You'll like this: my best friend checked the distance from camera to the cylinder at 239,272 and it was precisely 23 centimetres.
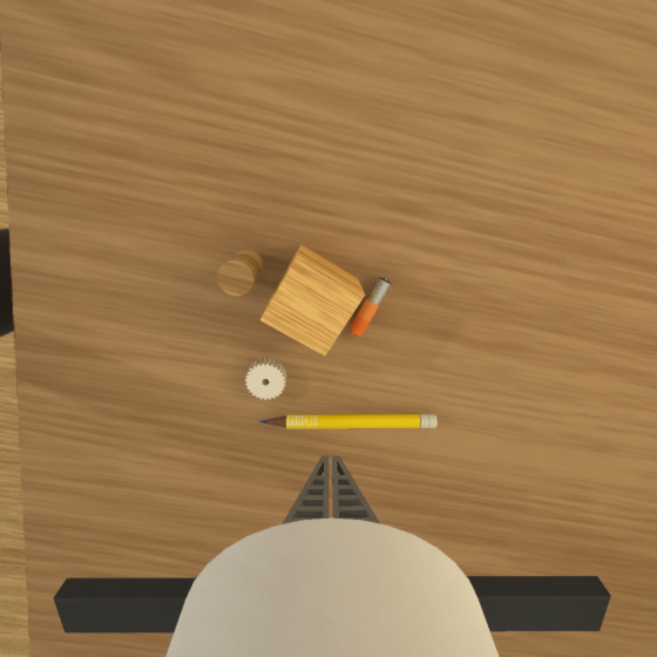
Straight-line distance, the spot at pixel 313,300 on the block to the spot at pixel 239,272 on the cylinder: 4.6 centimetres.
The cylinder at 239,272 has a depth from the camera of 23 centimetres.
